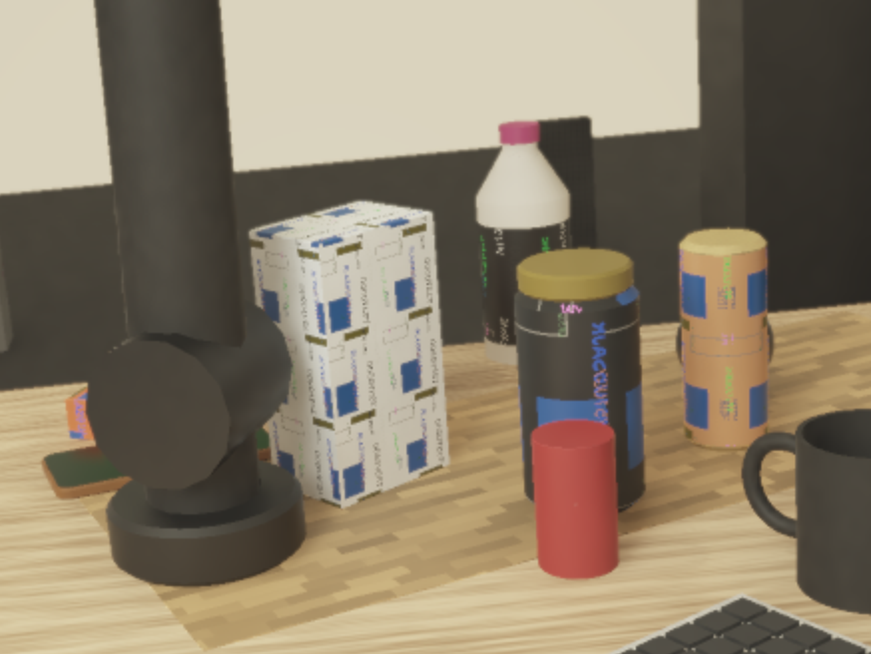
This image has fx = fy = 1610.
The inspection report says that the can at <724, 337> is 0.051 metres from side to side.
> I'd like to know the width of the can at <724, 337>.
0.051 metres
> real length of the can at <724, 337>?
~0.14 metres
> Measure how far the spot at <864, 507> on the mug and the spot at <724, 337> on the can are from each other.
~0.226 metres
